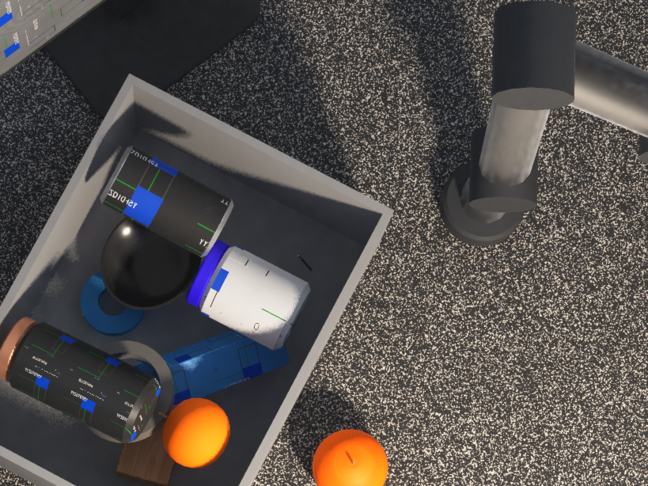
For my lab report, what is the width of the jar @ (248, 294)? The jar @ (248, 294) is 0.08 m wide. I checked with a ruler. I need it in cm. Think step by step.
Real size ≈ 8.0 cm, as given
There's nothing to calculate: the width is 8.0 cm.
